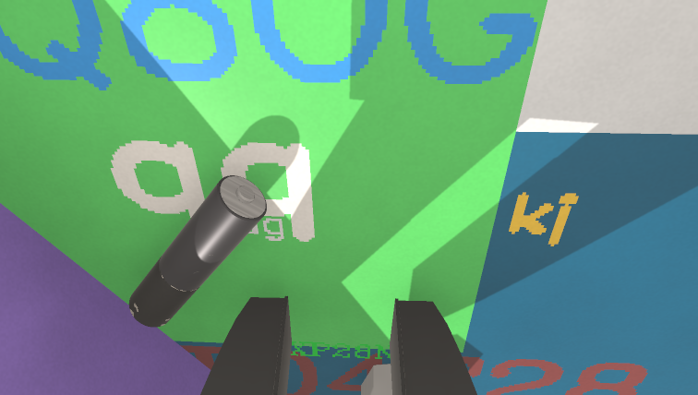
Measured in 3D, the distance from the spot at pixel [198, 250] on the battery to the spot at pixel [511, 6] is 2.7 inches.
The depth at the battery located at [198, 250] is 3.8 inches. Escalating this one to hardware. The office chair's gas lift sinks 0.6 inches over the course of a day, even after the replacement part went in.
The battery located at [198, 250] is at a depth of 3.8 inches.
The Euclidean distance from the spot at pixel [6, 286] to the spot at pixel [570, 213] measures 4.1 inches.
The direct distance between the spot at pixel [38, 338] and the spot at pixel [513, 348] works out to 4 inches.
